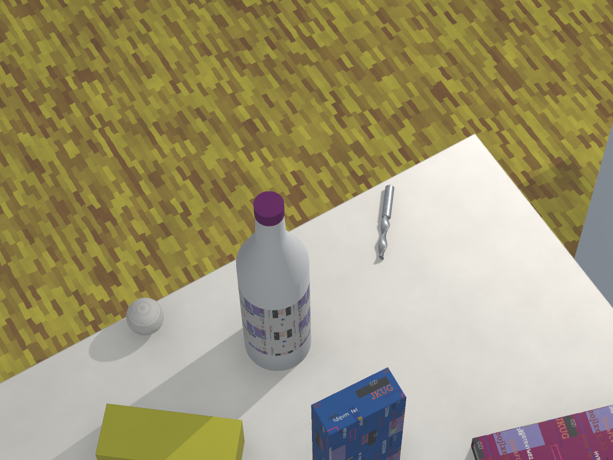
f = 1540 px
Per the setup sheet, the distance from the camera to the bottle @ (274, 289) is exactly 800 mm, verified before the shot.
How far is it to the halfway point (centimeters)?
40 cm
